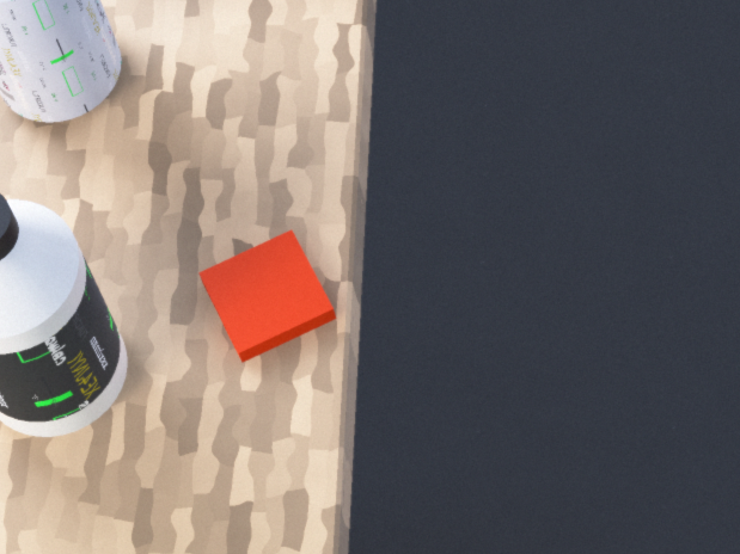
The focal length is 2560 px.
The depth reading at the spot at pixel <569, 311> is 2036 mm.
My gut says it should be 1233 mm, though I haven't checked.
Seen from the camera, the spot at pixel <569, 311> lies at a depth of 2036 mm.
